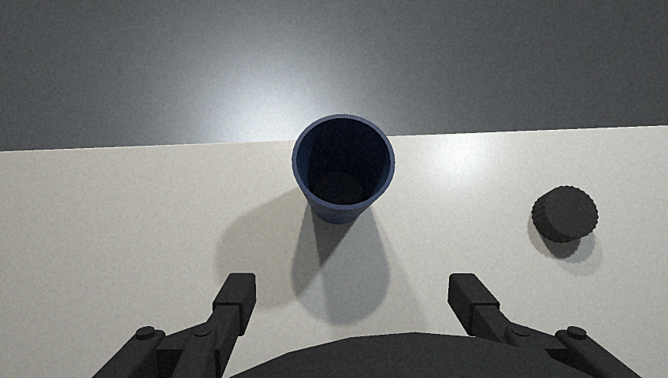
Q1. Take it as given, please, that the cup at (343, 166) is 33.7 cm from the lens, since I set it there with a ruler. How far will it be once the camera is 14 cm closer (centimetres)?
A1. 19.7

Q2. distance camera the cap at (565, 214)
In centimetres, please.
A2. 32.3

